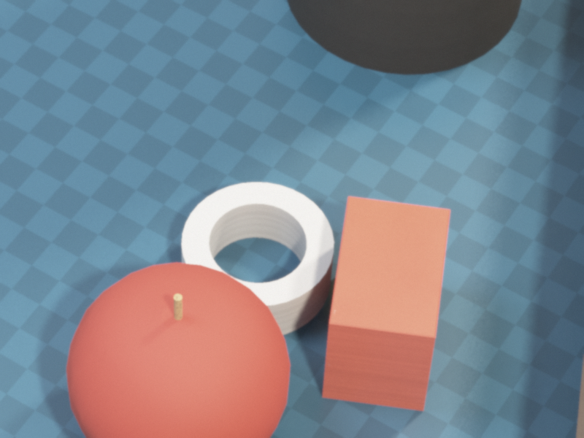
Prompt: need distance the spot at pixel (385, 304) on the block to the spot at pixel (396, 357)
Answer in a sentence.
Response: Measured in 3D, the distance from the spot at pixel (385, 304) on the block to the spot at pixel (396, 357) is 0.7 in.

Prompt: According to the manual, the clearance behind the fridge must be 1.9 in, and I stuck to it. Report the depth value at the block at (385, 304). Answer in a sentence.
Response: The block at (385, 304) has a depth from the camera of 26.9 in.

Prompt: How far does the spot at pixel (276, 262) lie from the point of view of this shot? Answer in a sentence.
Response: The camera depth at the spot at pixel (276, 262) is 29.2 in.

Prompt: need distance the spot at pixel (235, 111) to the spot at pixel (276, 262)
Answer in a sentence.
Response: The straight-line distance between the spot at pixel (235, 111) and the spot at pixel (276, 262) is 2.6 in.

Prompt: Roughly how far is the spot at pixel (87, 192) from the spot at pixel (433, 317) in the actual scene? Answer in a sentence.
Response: The segment joining the spot at pixel (87, 192) and the spot at pixel (433, 317) has a length of 5.6 in.

